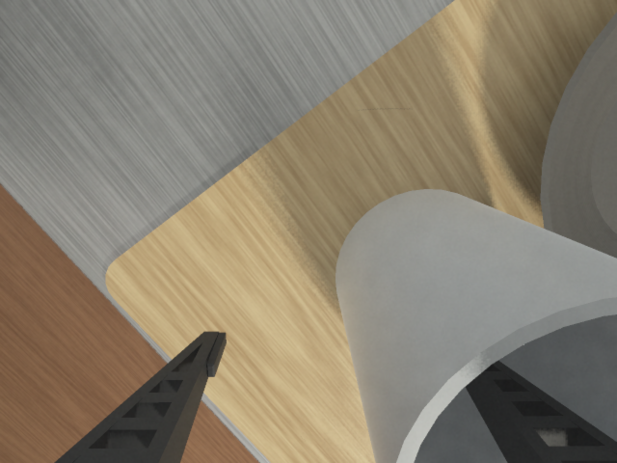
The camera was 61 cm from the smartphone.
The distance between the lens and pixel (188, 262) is 16.4 cm.
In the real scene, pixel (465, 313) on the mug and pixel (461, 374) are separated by 1.3 cm, point to point.
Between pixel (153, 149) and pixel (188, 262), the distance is 4.9 cm.
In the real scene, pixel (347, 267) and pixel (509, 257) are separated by 6.9 cm, point to point.
